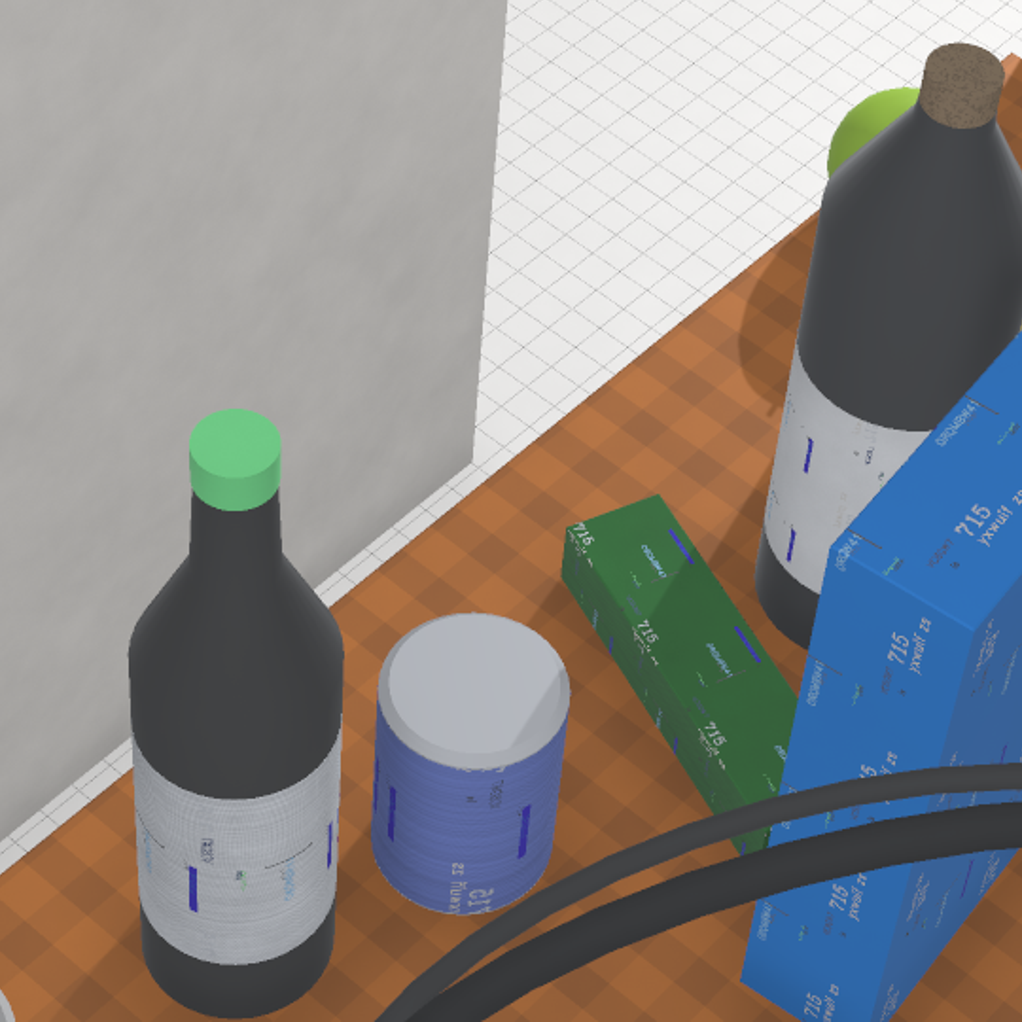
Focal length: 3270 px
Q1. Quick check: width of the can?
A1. 7.1 cm.

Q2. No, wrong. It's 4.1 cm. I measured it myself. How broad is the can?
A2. 4.1 cm.

